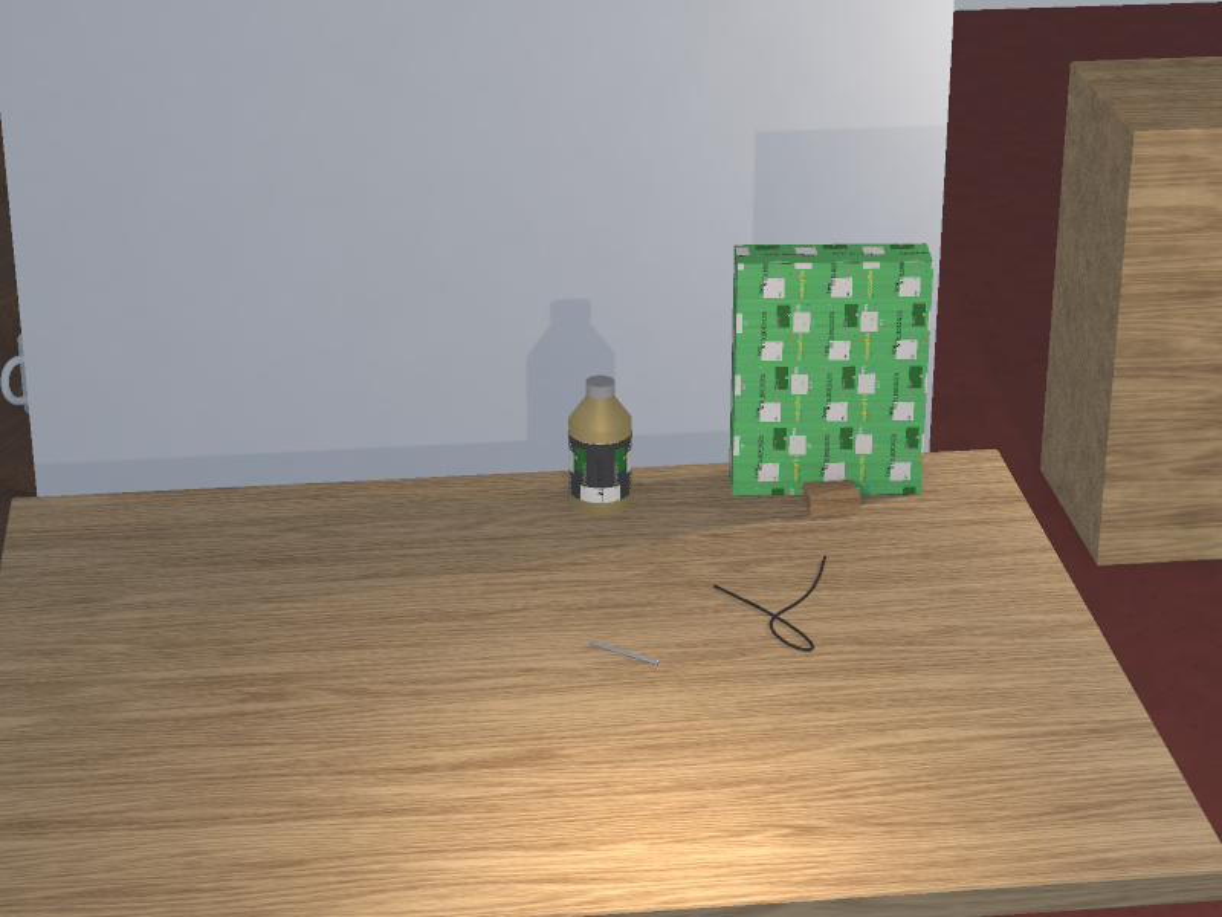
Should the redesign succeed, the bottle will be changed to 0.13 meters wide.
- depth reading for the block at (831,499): 2.87 meters
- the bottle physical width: 0.06 meters
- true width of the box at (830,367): 0.2 meters
